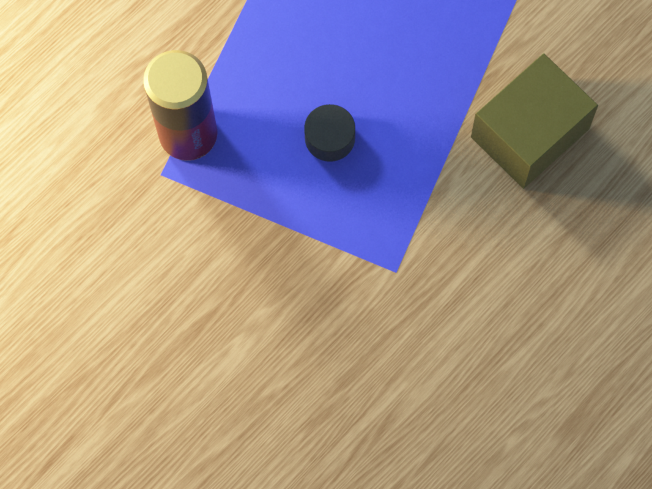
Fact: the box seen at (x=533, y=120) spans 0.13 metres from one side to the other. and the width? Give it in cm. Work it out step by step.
Actual size ≈ 13.0 cm (as stated)
No estimate is needed, so the answer is 13.0 cm.
